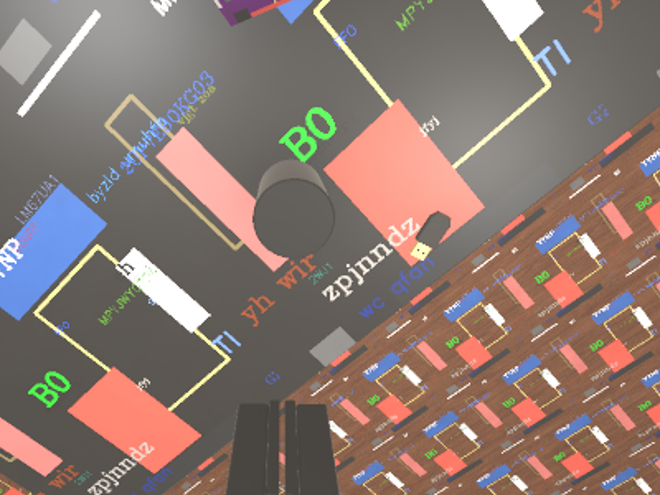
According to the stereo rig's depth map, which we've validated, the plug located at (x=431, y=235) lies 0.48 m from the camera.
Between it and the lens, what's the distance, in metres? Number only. 0.48
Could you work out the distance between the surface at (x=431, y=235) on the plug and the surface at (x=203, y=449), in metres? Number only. 0.393
